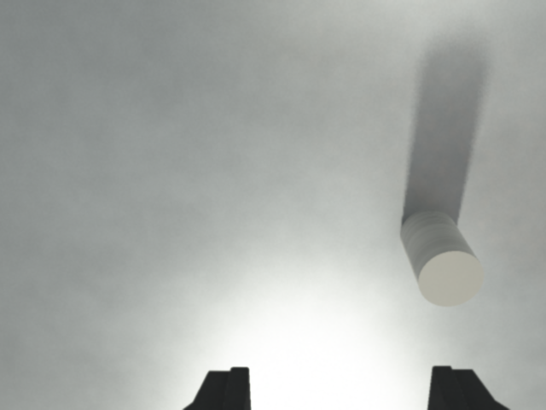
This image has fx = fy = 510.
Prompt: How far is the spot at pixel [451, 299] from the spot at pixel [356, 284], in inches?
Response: 2.5

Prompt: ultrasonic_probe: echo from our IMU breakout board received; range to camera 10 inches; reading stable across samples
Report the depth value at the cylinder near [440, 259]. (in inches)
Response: 8.8

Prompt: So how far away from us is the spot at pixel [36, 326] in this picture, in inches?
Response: 12

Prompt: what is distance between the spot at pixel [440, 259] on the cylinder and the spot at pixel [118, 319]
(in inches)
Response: 7.3

